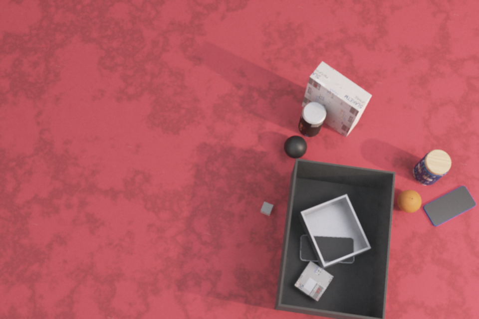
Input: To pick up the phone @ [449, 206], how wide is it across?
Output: 0.07 metres
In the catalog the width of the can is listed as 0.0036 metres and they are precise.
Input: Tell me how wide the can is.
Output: 0.0036 metres can't be right. It looks like about 0.06 metres.
